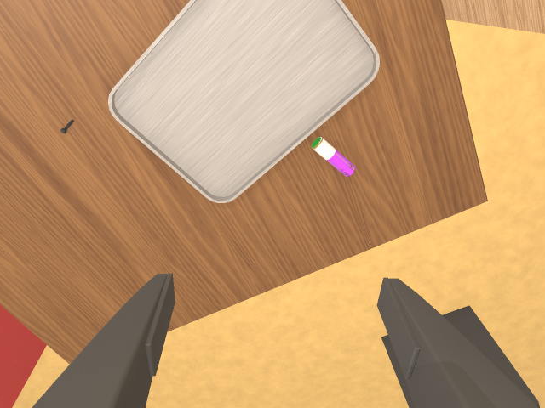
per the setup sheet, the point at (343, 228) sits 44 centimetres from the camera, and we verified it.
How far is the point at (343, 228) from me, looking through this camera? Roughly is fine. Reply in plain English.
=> Based on your figure, 44 centimetres.
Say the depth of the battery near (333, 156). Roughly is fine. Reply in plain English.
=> The camera is 38 centimetres from the battery near (333, 156).
